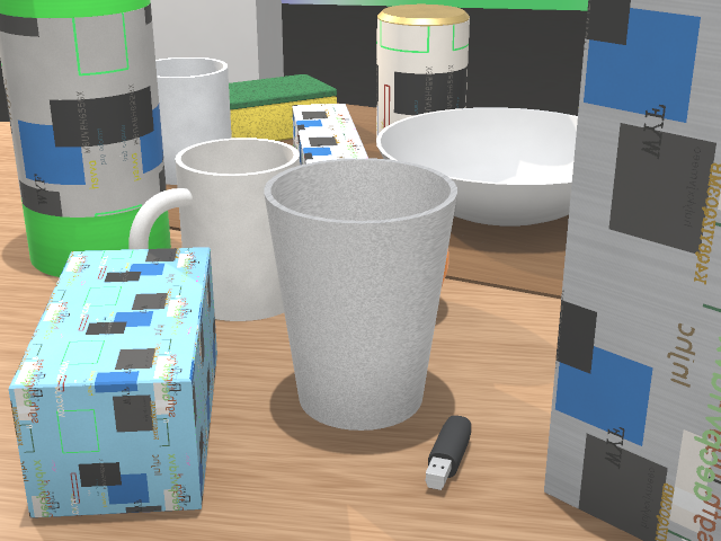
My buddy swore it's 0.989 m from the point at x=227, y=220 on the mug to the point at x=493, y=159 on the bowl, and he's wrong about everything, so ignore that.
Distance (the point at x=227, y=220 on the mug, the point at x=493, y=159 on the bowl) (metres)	0.298
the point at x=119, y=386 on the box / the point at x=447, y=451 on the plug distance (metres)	0.137
